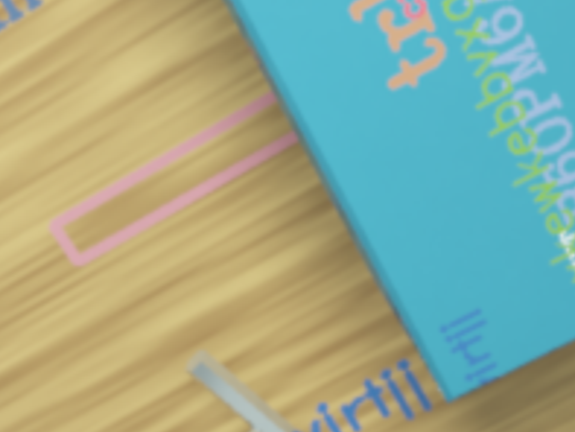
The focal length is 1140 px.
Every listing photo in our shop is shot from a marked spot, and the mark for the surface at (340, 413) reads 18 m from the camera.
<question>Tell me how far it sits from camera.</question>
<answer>18 m can't be right. It looks like about 17.5cm.</answer>
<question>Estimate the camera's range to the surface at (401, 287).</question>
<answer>About 12.9cm</answer>
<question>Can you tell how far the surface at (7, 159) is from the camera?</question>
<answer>About 15.4cm</answer>
